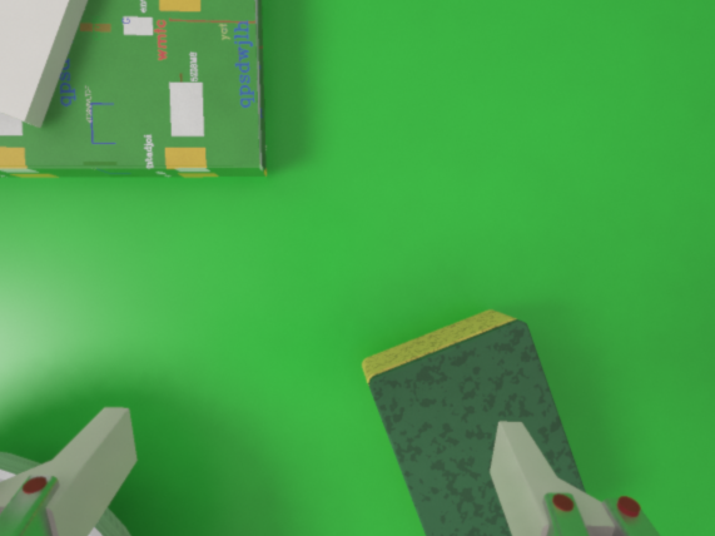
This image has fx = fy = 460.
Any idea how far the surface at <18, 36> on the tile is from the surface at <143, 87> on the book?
4.4 cm.

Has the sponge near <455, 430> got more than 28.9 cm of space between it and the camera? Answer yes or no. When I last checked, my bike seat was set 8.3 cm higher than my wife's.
No.

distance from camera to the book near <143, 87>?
18.6 cm.

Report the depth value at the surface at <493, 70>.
22.2 cm.

